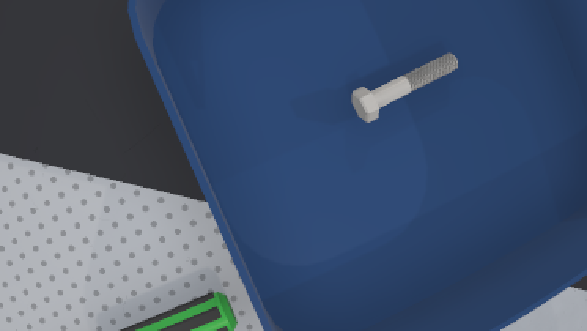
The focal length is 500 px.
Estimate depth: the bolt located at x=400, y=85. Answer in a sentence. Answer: Seen from the camera, the bolt located at x=400, y=85 lies at a depth of 256 millimeters.
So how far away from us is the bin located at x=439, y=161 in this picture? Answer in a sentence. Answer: The z-distance from the camera to the bin located at x=439, y=161 is 274 millimeters.
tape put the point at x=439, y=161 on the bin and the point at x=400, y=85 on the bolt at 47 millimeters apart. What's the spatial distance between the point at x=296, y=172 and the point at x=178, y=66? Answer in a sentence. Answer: The straight-line distance between the point at x=296, y=172 and the point at x=178, y=66 is 77 millimeters.
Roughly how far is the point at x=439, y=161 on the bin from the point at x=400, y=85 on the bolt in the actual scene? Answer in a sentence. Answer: The distance from the point at x=439, y=161 on the bin to the point at x=400, y=85 on the bolt is 47 millimeters.
